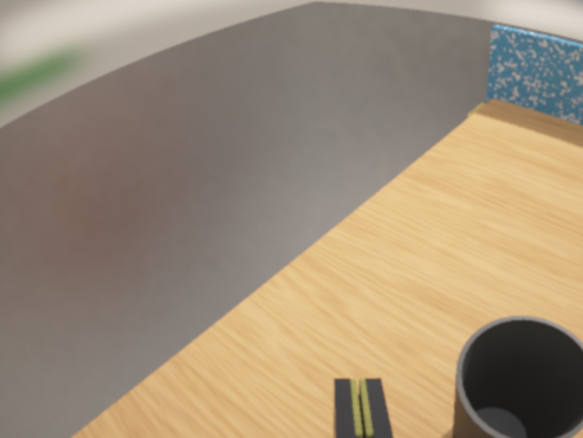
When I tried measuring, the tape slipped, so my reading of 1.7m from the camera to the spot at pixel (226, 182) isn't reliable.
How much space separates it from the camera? about 1.902m
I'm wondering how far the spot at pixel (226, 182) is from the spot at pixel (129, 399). about 1.633m
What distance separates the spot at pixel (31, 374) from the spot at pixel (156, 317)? about 0.509m
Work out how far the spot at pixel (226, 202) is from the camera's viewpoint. about 1.778m
